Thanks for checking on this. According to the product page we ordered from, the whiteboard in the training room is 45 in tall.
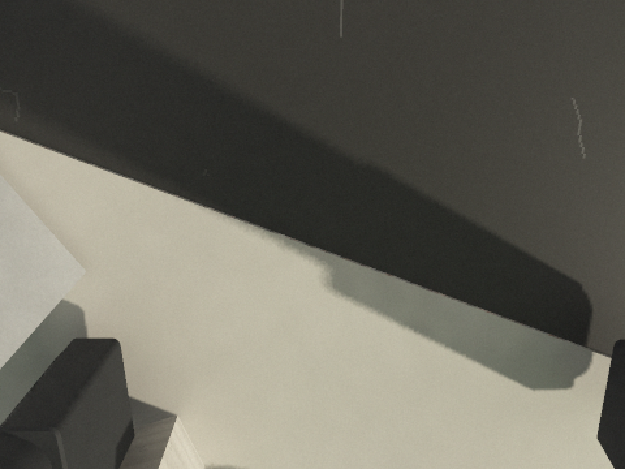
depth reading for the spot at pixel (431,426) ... 5.2 in
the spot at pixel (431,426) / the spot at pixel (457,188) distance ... 2.2 in
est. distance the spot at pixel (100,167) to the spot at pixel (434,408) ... 3.4 in
